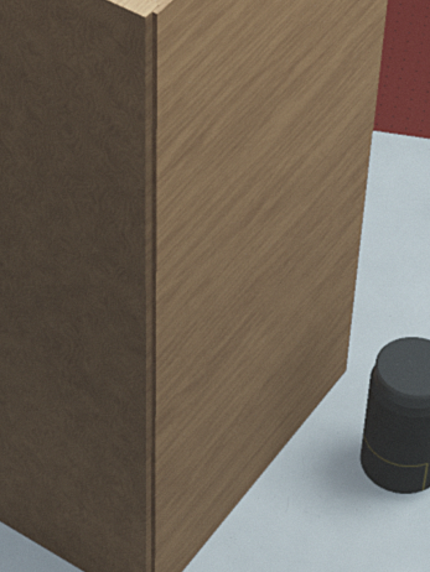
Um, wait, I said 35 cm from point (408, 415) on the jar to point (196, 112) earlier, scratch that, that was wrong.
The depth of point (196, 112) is 119.8 cm.
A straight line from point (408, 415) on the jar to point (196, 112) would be 41.6 cm long.
